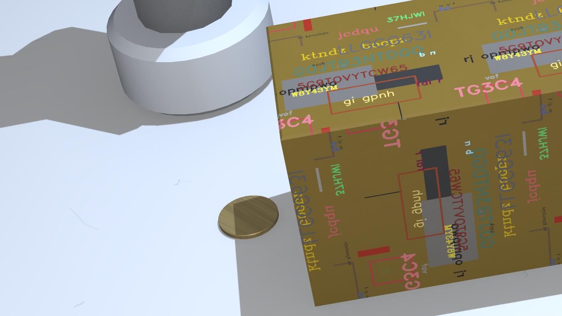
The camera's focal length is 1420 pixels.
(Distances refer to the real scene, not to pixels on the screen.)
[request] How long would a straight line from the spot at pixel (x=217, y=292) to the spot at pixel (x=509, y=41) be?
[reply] 138 mm
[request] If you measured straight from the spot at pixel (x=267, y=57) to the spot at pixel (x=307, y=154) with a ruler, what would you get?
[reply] 151 mm
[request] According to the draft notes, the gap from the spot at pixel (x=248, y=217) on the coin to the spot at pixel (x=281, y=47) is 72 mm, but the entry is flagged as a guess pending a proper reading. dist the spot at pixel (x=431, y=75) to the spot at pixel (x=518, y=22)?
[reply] 39 mm
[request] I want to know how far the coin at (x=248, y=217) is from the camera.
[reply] 539 mm
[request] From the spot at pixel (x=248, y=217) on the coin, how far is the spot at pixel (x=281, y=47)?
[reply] 79 mm
